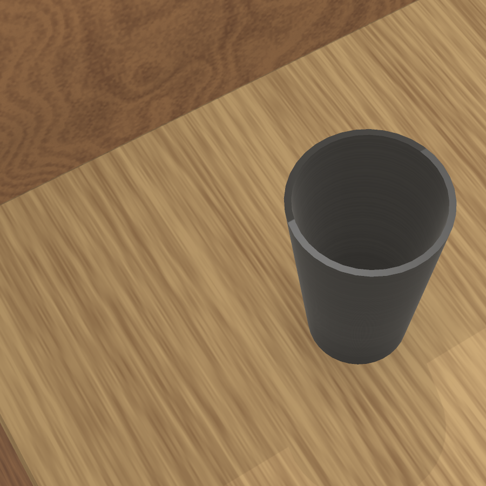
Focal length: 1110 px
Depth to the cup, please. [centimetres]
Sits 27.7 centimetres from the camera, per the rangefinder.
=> 27.7 centimetres
